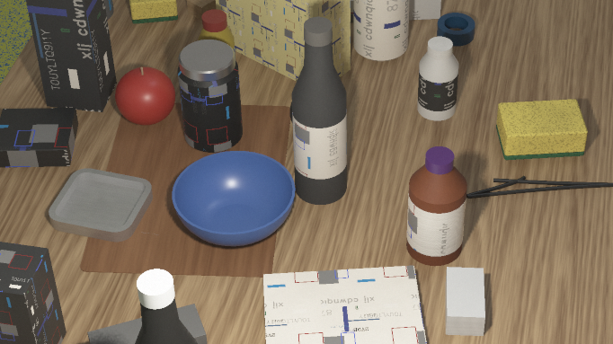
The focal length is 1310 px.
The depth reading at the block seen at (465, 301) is 1.35 m.
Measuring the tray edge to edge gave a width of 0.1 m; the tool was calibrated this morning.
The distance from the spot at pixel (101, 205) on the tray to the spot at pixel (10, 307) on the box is 0.26 m.
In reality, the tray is 0.1 m wide.
